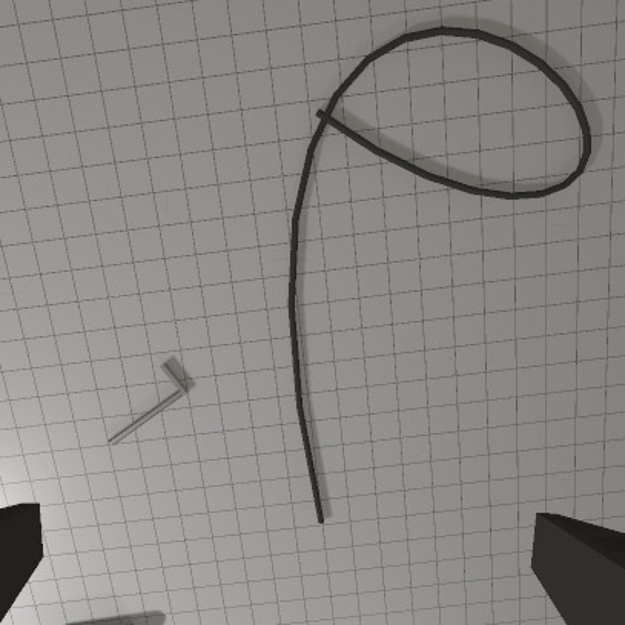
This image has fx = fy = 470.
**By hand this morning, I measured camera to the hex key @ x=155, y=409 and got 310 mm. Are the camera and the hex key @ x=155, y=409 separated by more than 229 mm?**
Yes

